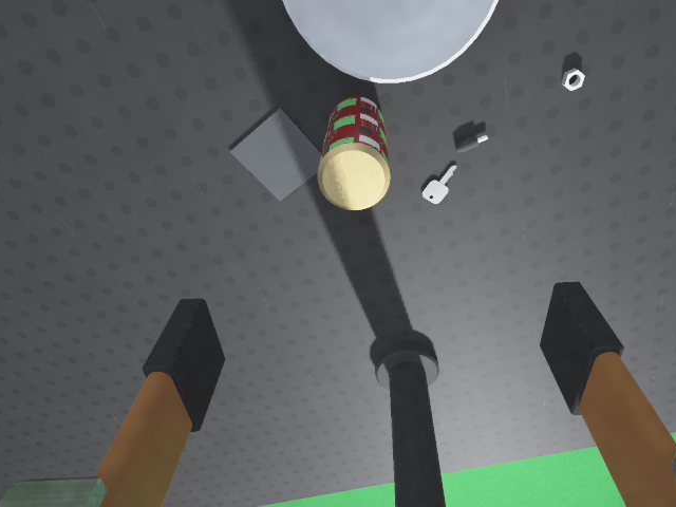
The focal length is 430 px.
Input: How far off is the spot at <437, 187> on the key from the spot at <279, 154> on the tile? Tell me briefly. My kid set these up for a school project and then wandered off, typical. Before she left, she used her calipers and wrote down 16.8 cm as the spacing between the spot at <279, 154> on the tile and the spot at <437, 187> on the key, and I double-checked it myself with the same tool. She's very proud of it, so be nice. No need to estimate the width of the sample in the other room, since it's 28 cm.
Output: 16.8 cm
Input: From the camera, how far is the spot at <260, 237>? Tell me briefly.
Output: 50 cm.
